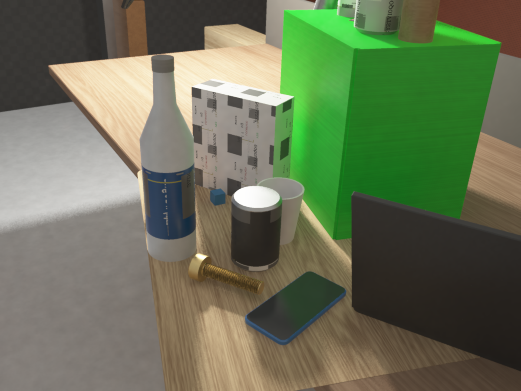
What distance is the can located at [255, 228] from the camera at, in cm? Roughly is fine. 77 cm.
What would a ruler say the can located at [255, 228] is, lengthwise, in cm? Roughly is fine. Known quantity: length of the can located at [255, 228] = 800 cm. 800 cm can't be right. It looks like about 13 cm.
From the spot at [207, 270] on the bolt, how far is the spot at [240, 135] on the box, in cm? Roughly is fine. Just about 28 cm.
